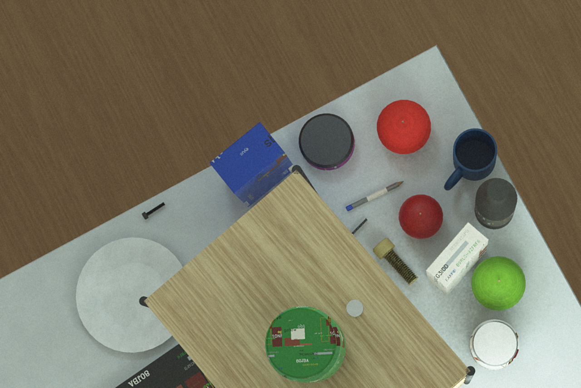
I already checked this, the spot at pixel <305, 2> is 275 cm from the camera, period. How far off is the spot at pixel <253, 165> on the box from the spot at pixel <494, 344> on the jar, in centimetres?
35 cm
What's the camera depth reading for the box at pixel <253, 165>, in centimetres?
191 cm
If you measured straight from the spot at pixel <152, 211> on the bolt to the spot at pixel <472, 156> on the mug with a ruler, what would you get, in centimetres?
41 cm
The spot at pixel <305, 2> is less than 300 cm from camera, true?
Yes
